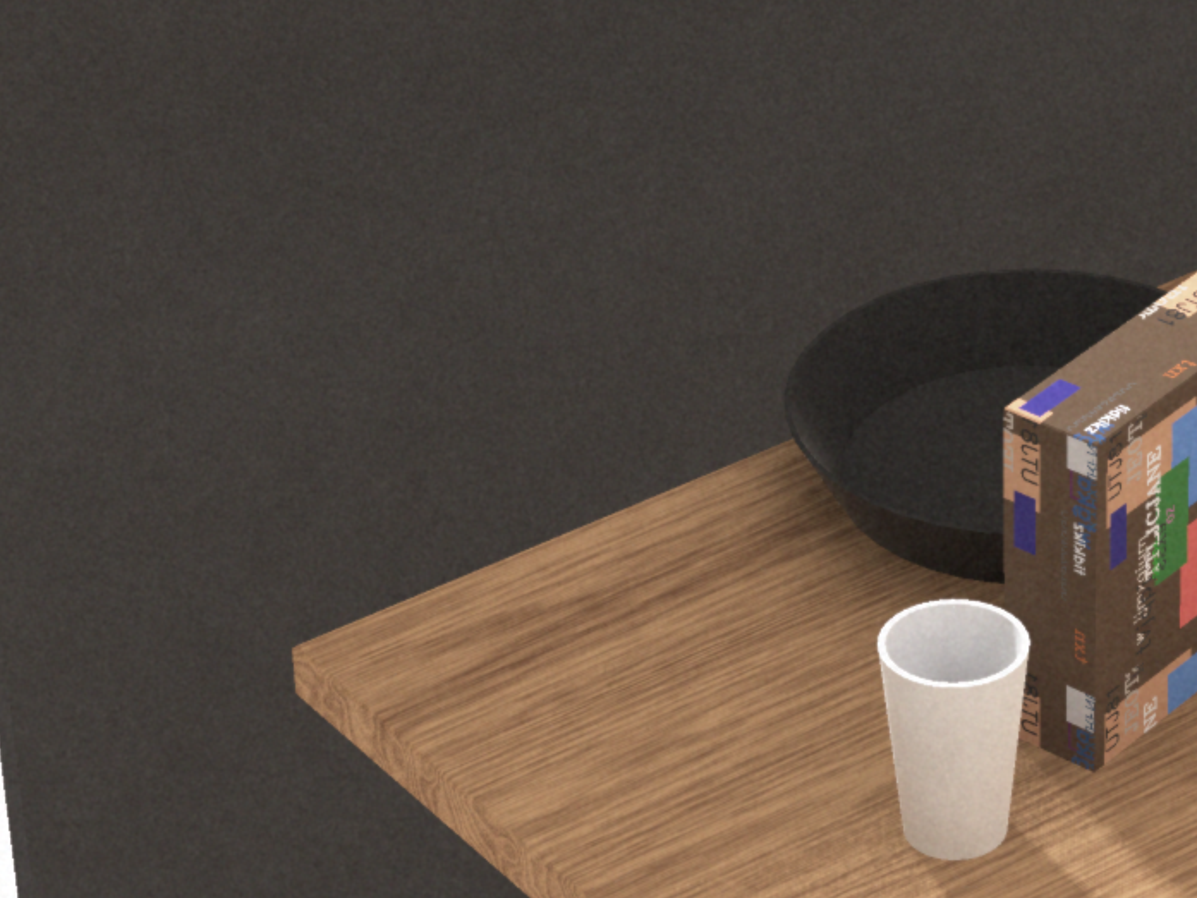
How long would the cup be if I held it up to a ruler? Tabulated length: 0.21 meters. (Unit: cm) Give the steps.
True span = 21.0 cm (your figure)
No estimate is needed, so the answer is 21.0 cm.
